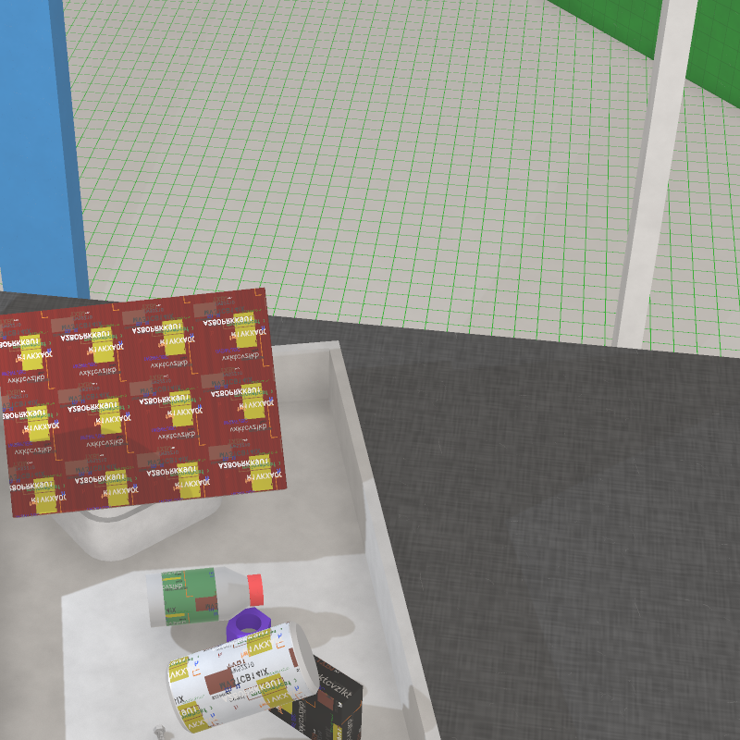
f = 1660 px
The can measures 0.06 m across.
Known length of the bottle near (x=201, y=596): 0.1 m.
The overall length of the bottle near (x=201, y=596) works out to 0.1 m.
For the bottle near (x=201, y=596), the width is 0.05 m.
